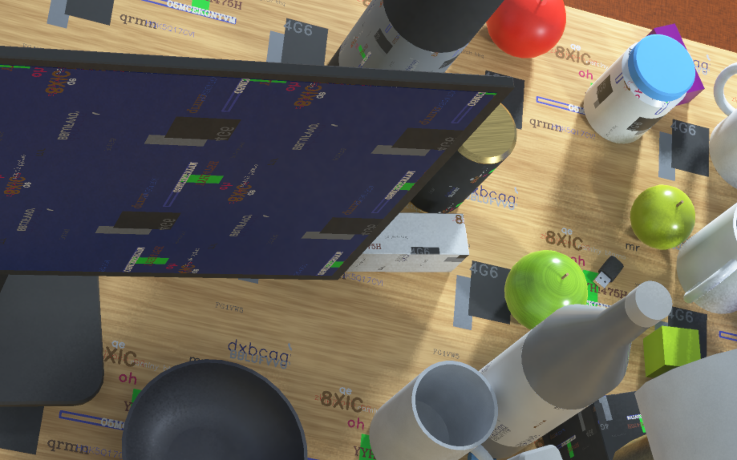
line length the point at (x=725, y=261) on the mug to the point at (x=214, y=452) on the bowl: 0.5 m
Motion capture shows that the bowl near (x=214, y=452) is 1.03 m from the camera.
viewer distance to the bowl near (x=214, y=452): 1.03 m
